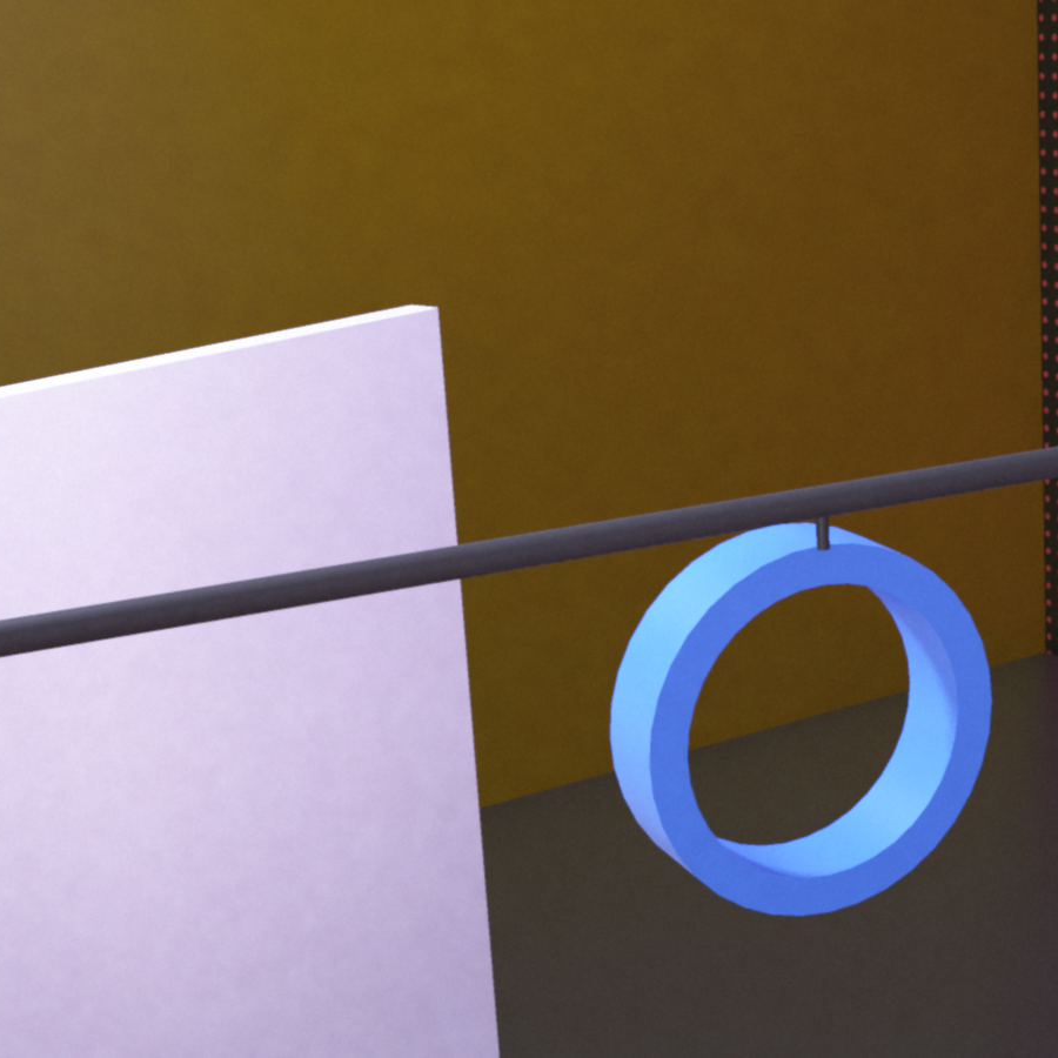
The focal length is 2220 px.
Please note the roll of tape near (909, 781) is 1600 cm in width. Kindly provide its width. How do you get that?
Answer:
1600 cm can't be right, so I'll go by the picture.
Depth ≈ 55.9 cm
Endpoints: (638, 625), (960, 809)
Apparent size = √((960 - 638)² + (809 - 625)²) = 371 px
Real size = depth × apparent size / focal length = 55.9 × 371 / 2220 = 9.3 cm
